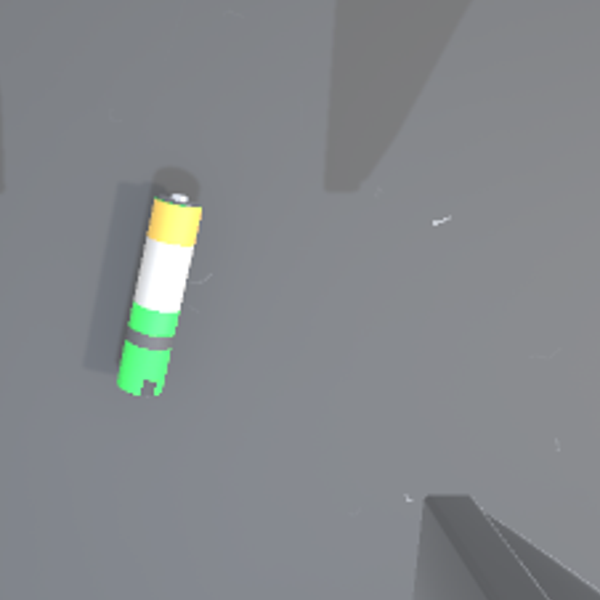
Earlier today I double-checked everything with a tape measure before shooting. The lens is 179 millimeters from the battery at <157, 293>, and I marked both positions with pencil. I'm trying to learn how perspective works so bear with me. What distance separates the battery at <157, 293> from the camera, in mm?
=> 179
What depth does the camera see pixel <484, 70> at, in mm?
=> 191
